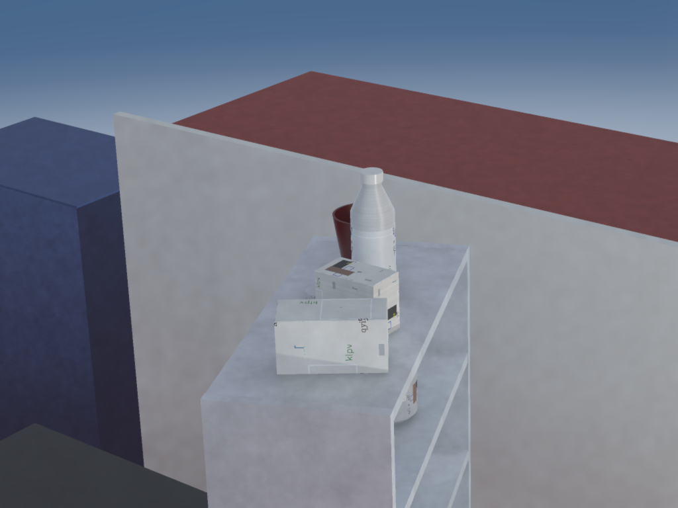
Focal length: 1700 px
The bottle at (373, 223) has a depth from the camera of 2.21 meters.
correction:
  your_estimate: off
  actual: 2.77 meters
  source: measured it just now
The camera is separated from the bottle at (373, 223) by 2.77 meters.
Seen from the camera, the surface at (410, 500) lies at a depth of 2.66 meters.
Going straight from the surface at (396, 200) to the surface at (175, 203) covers 0.71 meters.
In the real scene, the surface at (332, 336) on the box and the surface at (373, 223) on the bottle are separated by 0.27 meters, point to point.
